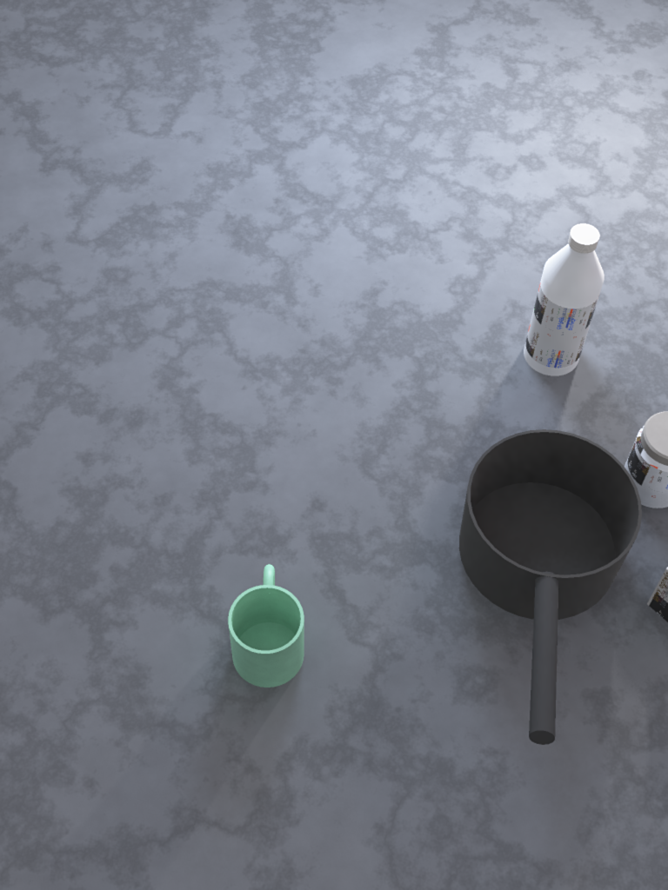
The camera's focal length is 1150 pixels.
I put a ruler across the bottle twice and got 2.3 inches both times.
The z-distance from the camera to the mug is 41.1 inches.
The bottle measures 2.3 inches across.
